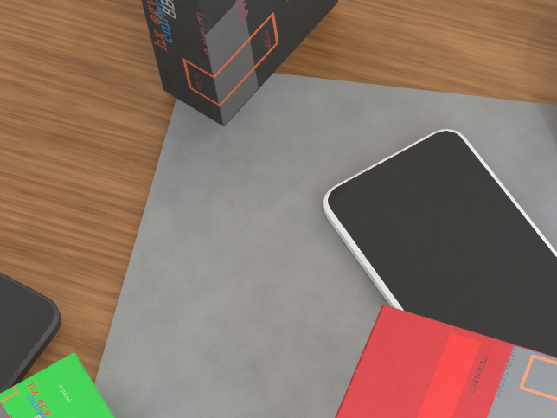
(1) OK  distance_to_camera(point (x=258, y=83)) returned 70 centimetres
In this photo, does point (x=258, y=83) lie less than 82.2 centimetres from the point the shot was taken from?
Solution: yes
